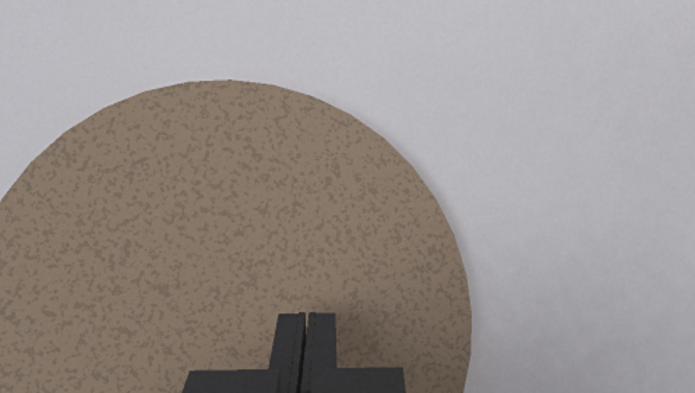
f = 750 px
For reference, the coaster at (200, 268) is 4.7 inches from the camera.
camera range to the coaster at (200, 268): 4.7 inches.
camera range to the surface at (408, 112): 5.3 inches.
